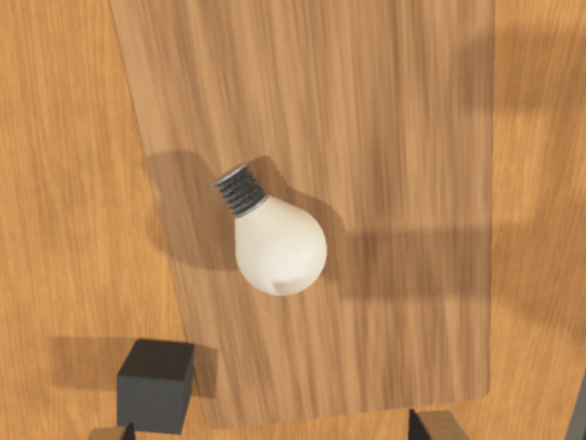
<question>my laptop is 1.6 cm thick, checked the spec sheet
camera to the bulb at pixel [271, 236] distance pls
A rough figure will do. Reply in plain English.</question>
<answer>The range from the camera to the bulb at pixel [271, 236] is 22 cm.</answer>
